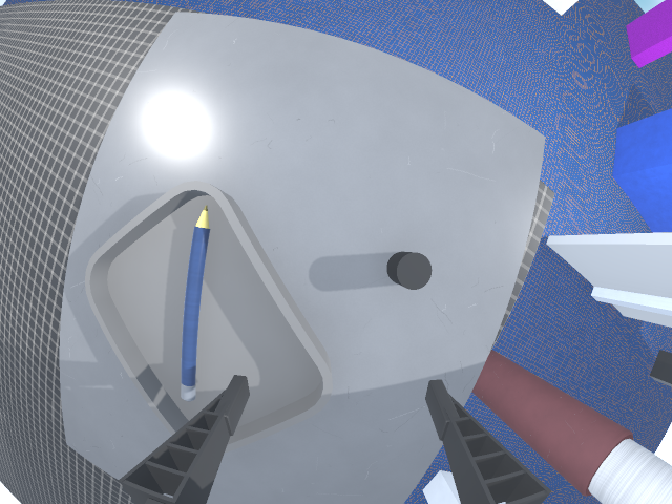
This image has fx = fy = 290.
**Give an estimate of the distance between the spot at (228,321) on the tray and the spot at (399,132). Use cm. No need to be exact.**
14 cm

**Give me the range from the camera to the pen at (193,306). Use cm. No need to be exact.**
14 cm

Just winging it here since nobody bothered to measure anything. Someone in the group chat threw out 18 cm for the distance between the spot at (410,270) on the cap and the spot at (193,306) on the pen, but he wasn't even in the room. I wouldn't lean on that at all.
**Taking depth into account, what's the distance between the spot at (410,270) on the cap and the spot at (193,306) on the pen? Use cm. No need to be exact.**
11 cm

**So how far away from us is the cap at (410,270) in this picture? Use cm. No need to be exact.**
13 cm

